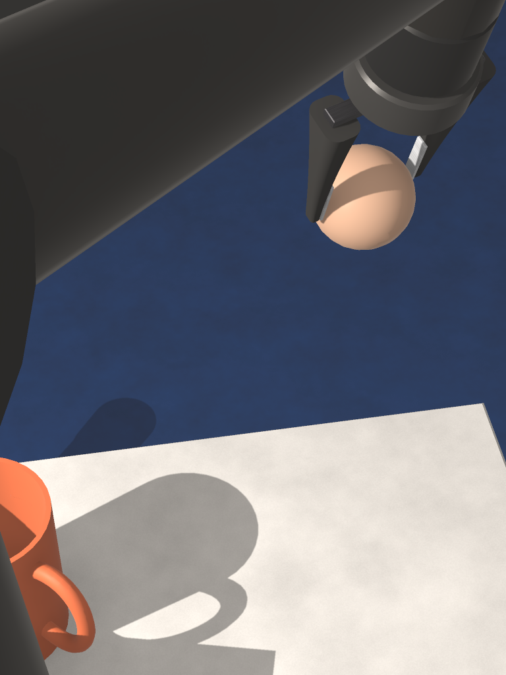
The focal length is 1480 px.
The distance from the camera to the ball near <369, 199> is 90.6 centimetres.
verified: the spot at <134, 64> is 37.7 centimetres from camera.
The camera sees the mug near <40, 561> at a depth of 80 centimetres.
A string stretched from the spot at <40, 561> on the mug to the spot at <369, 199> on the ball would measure 29.7 centimetres.
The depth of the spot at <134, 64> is 37.7 centimetres.
